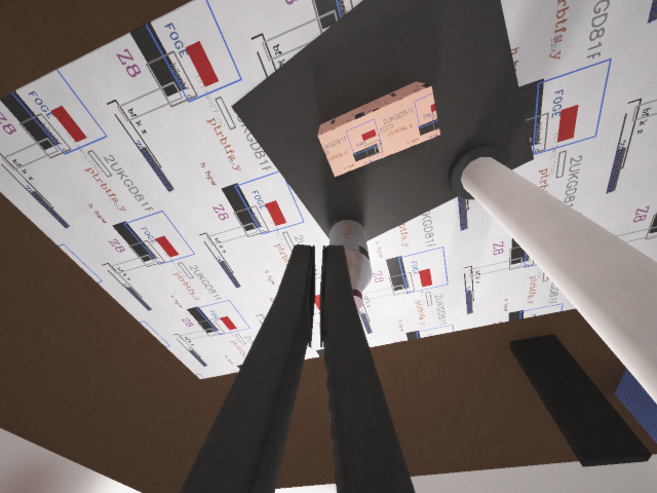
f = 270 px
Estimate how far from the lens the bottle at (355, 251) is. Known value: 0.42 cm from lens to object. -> That 0.42 cm doesn't fit this picture. I'd estimate 0.42 m.
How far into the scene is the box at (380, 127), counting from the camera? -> 0.355 m
